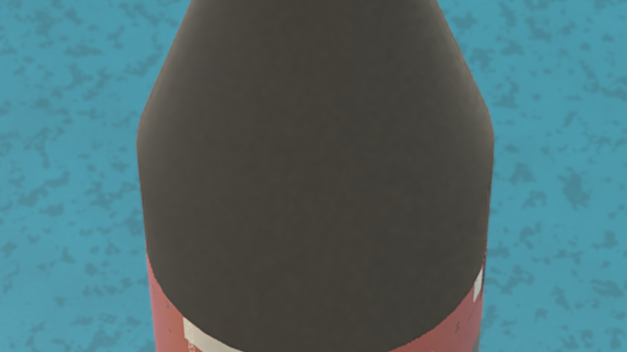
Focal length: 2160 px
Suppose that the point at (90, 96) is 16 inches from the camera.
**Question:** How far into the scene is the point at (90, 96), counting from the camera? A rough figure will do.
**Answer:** 16 inches

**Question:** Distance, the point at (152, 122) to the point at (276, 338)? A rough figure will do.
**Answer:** about 1 inch

